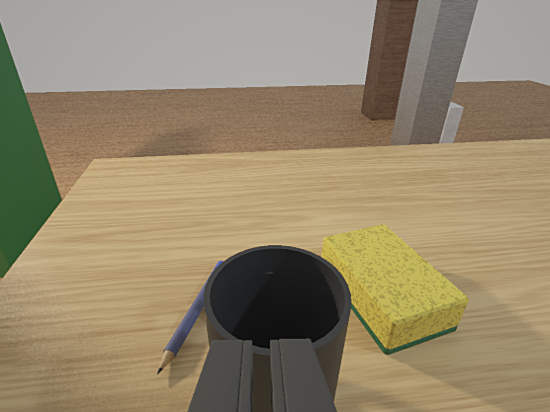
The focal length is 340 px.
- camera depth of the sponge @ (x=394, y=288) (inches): 10.8
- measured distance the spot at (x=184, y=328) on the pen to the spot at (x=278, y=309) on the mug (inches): 3.7
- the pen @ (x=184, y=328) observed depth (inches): 10.6
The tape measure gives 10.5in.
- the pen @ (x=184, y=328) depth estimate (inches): 10.5
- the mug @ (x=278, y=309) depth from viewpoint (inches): 8.5
